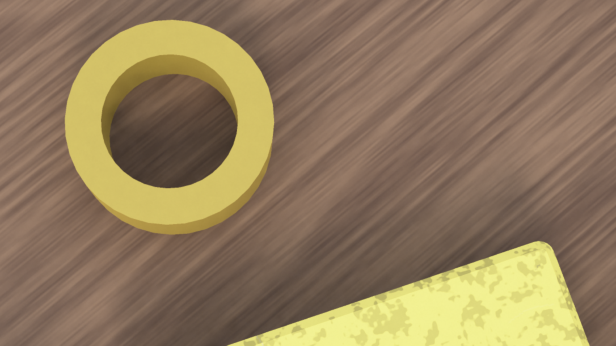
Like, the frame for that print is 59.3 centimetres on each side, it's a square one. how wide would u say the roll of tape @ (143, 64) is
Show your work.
Depth ≈ 30.2 cm
Endpoints: (65, 116), (272, 137)
Span in pixels = √((272 - 65)² + (137 - 116)²) = 208 px
Focal length ≈ 1300 px
Actual span = depth · span in pixels / focal length = 30.2 · 208 / 1300 = 4.8 cm
